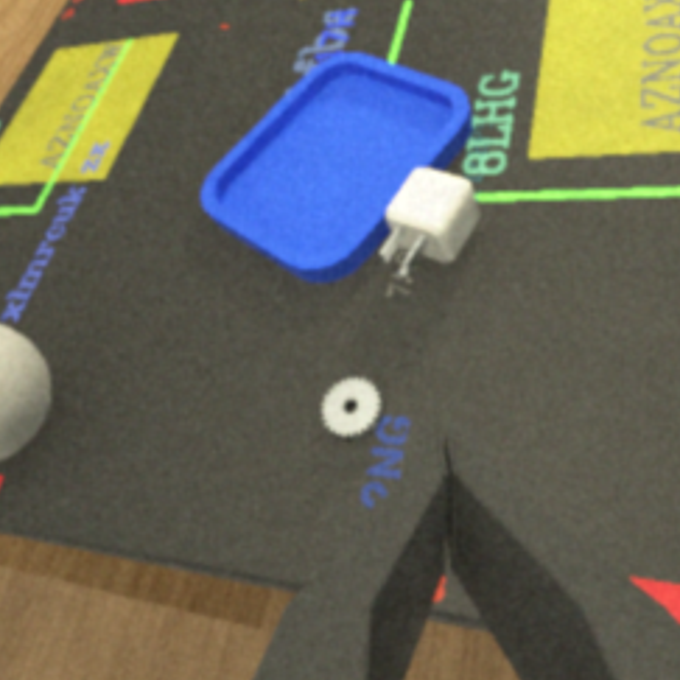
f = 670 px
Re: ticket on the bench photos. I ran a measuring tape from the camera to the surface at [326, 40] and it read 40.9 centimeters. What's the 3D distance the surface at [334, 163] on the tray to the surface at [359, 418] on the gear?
About 14.8 centimeters.
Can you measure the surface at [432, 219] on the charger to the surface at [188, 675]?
About 115.4 centimeters.
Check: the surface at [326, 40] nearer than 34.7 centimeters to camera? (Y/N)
N.
